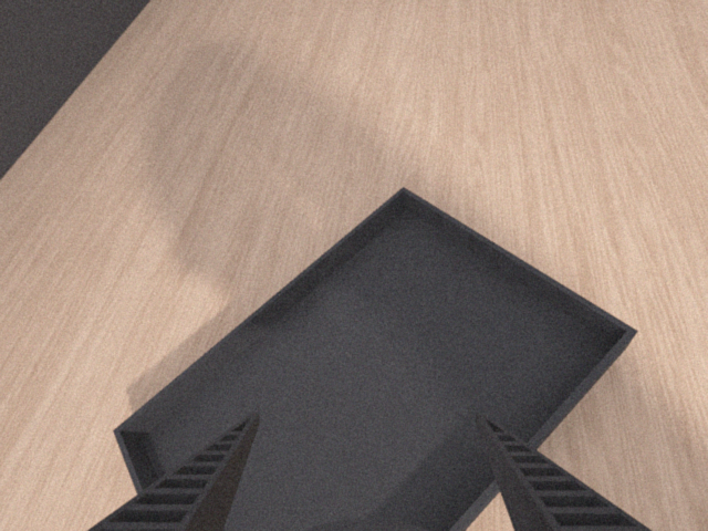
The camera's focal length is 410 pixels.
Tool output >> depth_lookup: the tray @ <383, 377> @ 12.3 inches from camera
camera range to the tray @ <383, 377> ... 12.3 inches
